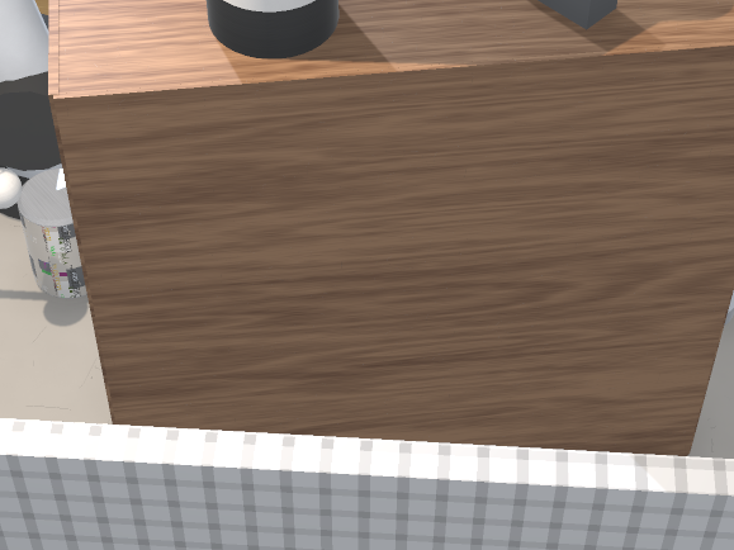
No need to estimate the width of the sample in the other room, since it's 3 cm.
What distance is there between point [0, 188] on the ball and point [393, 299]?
37 cm
